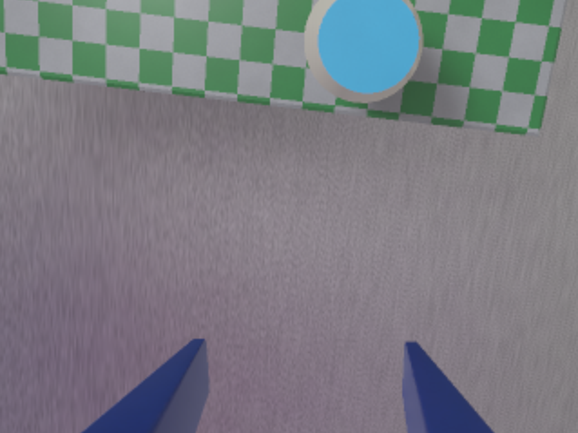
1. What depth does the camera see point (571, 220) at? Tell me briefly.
Estimated at 46.3 inches.
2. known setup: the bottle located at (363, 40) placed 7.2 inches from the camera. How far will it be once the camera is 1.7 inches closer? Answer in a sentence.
It works out to 5.5 inches.
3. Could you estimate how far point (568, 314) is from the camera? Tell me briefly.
Depth: 48.2 inches.
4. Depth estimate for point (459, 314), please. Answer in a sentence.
It's 48.9 inches away.
